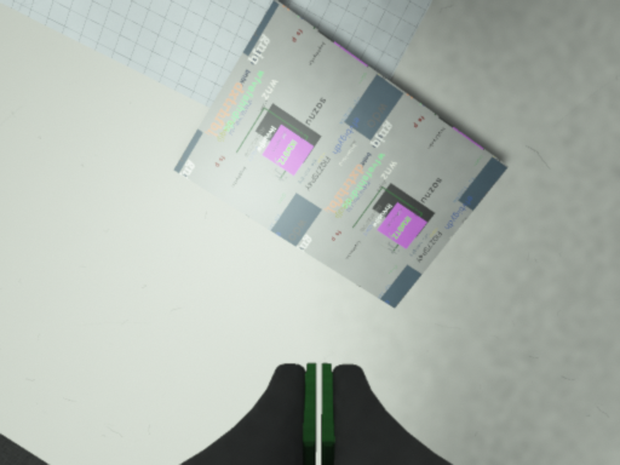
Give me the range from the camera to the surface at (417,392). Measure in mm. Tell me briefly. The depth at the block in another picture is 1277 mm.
The surface at (417,392) is at a depth of 412 mm.

